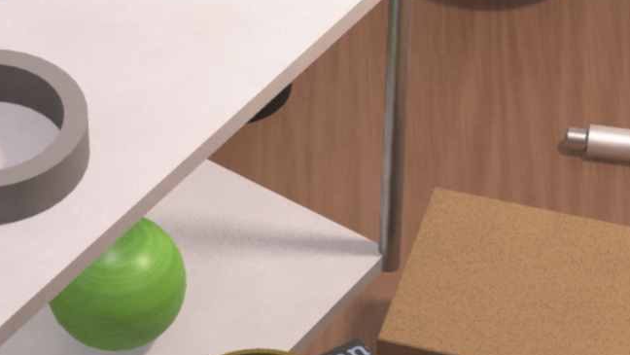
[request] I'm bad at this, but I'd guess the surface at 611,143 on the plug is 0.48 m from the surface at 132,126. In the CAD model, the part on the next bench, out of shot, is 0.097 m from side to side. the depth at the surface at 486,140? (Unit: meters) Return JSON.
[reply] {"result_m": 1.64}
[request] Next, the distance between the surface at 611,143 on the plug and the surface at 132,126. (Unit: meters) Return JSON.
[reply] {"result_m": 0.39}
